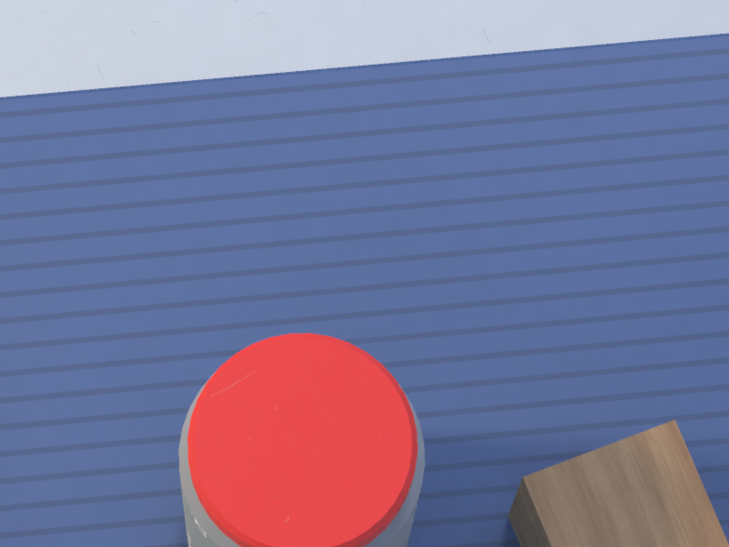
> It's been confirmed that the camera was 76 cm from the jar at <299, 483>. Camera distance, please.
76 cm.
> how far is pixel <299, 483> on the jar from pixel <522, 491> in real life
Roughly 9.5 cm.
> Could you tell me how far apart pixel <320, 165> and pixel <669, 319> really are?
Roughly 11.3 cm.
